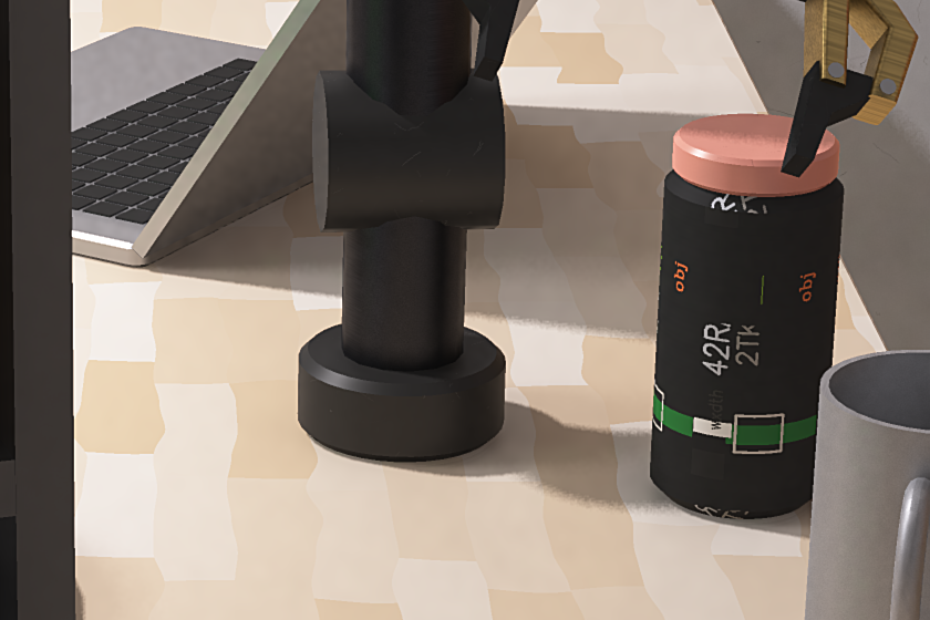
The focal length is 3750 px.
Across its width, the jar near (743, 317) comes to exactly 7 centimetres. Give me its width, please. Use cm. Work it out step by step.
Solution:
True size = 7.0 cm (given)
No estimate is needed, so the answer is 7.0 cm.
